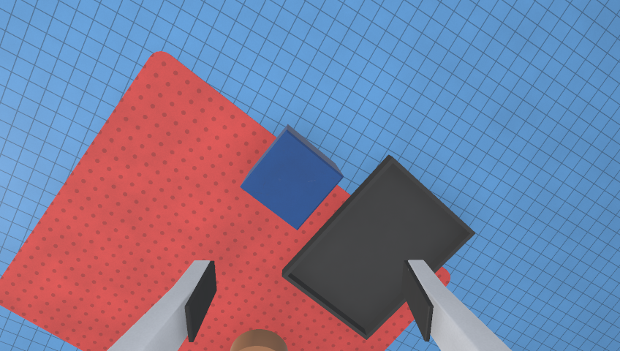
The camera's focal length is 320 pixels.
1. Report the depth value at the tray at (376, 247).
Approximately 30.1 cm.
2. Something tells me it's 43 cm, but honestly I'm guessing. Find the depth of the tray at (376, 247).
Looks like 30.1 cm.
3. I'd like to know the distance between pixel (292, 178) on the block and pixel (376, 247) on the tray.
12.1 cm
